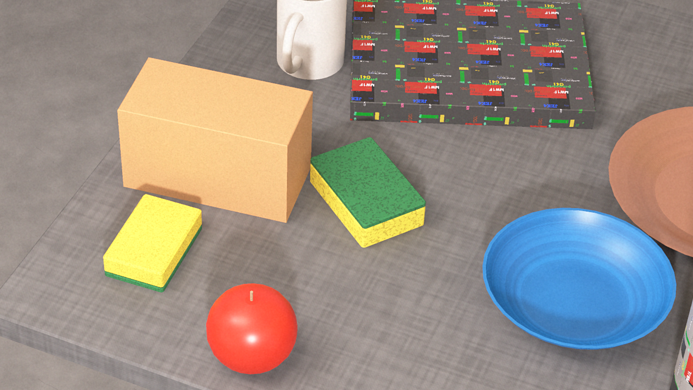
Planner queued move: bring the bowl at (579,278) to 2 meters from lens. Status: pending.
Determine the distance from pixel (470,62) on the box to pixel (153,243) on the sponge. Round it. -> 0.4 meters.
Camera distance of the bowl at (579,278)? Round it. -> 1.5 meters.
